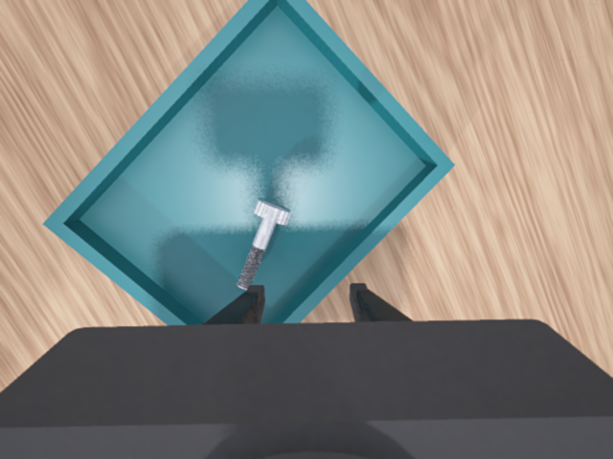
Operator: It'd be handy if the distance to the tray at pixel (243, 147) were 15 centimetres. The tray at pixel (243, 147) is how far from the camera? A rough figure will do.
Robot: ~20 centimetres
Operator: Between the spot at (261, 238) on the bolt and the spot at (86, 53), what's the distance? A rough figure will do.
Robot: ~13 centimetres
